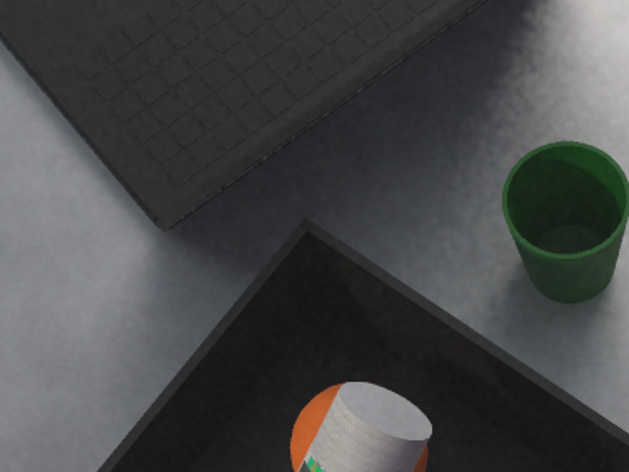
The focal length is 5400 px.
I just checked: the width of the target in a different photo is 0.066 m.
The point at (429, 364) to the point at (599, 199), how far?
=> about 0.15 m
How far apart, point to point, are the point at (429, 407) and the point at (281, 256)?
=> about 0.15 m
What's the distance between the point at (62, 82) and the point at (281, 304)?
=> about 0.24 m
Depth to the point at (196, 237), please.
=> about 3.39 m
